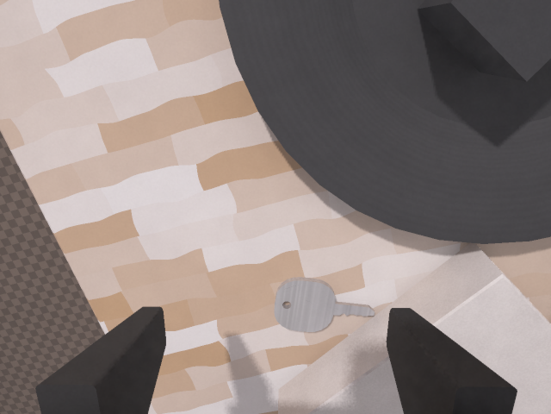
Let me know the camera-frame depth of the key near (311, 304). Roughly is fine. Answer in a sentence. Seen from the camera, the key near (311, 304) lies at a depth of 8 inches.
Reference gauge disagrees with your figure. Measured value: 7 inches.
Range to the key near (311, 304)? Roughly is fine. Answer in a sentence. The z-distance from the camera to the key near (311, 304) is 7 inches.
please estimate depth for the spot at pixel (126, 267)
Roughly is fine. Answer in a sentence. The distance between the lens and the spot at pixel (126, 267) is 7 inches.
